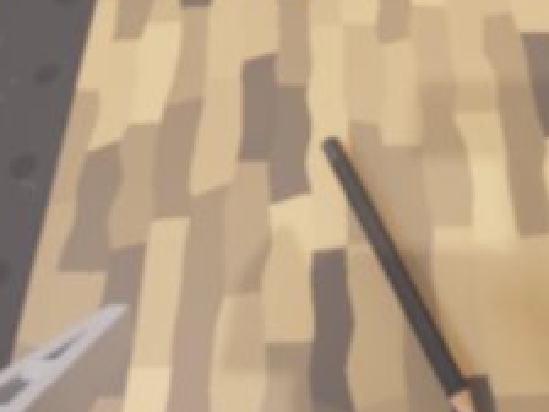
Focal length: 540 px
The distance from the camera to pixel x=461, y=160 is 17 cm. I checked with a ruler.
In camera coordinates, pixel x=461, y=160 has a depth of 17 cm.
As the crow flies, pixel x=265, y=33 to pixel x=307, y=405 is 13.1 cm.
